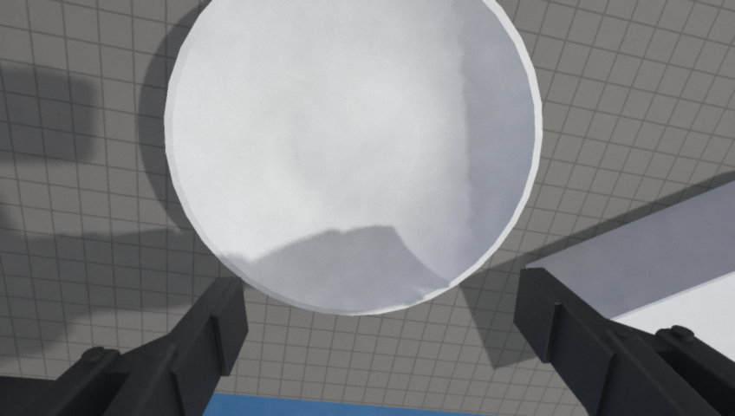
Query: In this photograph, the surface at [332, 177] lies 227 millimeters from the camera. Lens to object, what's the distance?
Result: 227 millimeters
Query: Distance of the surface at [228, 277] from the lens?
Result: 154 millimeters
